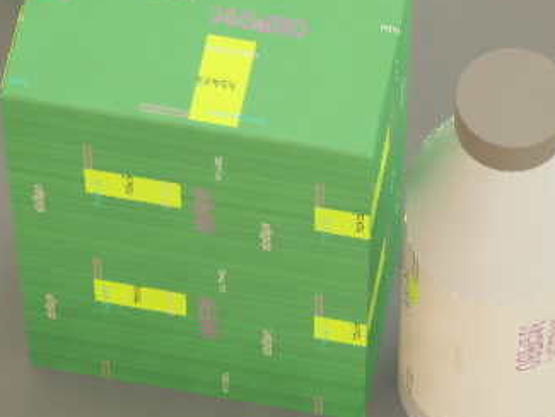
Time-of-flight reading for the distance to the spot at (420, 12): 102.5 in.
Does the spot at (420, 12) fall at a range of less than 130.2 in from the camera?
Yep.
